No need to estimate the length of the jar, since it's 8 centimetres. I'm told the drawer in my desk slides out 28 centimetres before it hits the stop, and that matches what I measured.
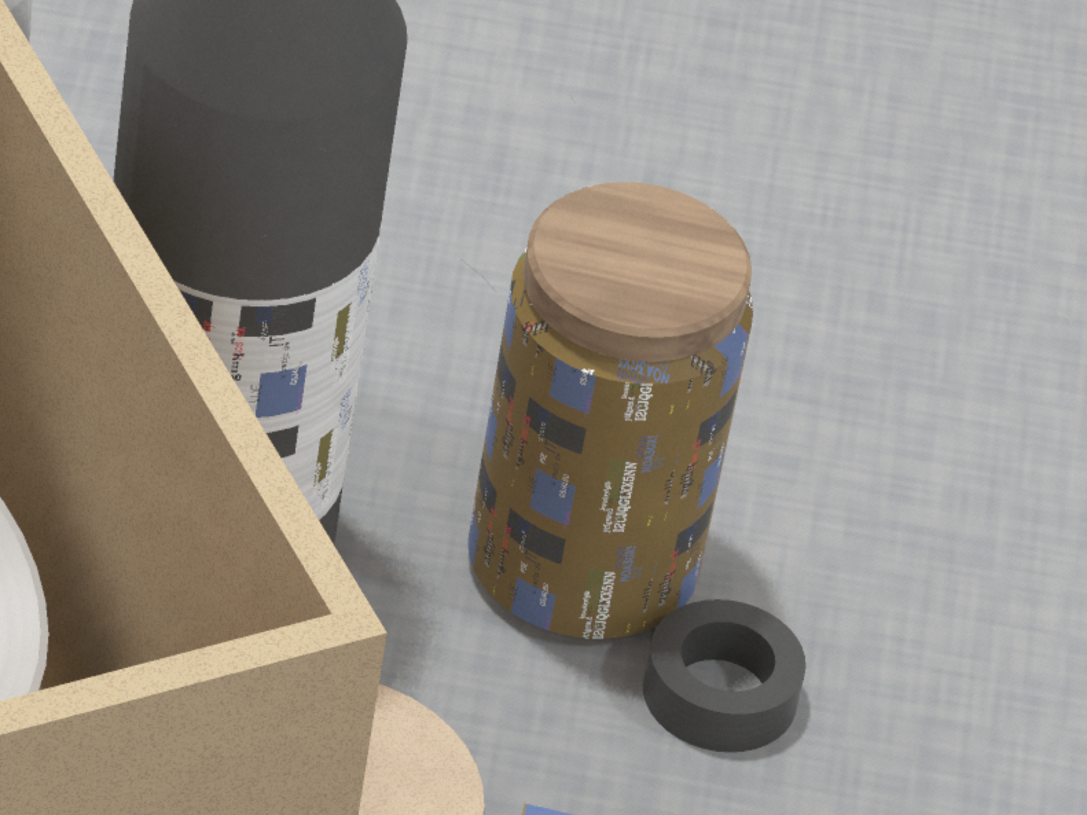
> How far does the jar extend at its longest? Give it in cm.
The overall length of the jar works out to 8 centimetres.
